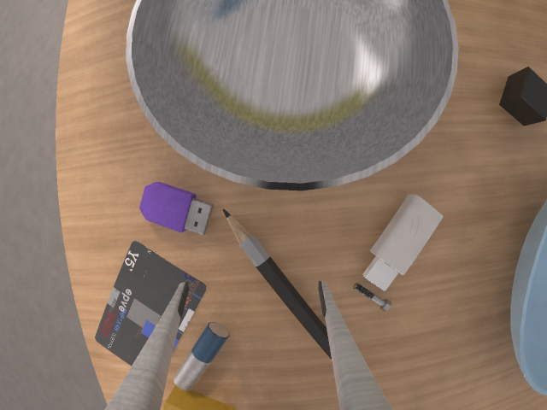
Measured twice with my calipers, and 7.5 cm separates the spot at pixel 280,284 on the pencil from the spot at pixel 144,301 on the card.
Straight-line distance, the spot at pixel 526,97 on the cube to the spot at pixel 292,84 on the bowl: 12.1 cm.
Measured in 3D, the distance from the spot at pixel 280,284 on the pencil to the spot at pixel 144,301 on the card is 7.5 cm.
